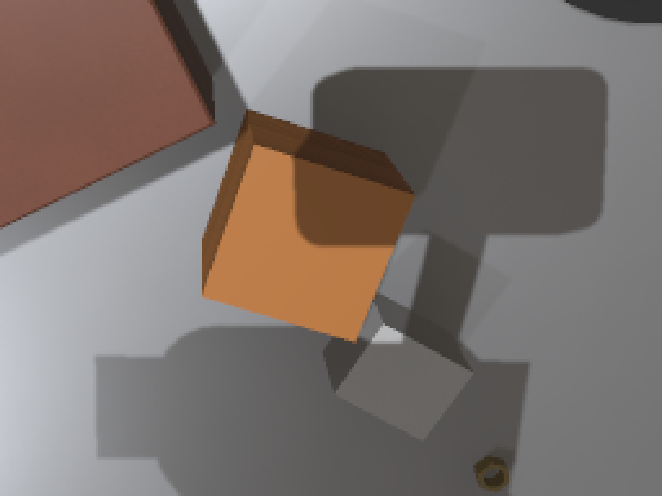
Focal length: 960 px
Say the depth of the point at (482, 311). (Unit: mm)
302 millimetres
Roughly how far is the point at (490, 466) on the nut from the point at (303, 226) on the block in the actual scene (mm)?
120 millimetres
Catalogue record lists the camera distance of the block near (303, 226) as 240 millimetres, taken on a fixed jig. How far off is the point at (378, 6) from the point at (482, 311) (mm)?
98 millimetres
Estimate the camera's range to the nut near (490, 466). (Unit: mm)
315 millimetres
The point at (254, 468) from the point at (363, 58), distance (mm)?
136 millimetres
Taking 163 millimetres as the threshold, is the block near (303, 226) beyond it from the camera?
yes
